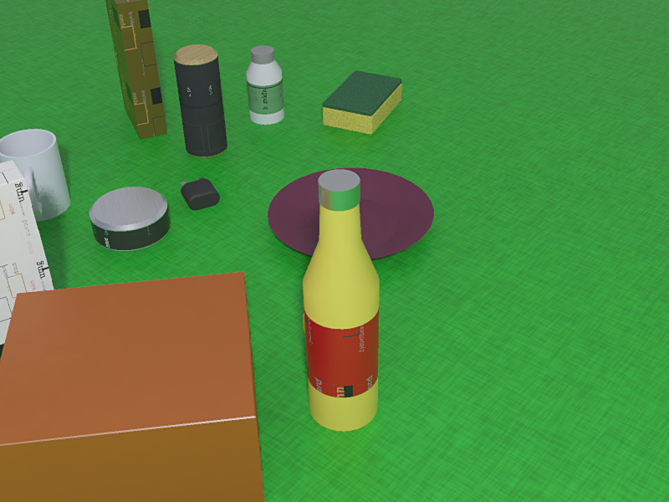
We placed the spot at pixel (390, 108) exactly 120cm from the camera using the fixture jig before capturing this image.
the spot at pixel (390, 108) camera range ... 120cm.
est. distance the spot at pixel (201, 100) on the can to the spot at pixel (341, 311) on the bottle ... 48.6cm.
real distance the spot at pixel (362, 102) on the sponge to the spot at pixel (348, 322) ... 54.5cm.
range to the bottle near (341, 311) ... 66.8cm.
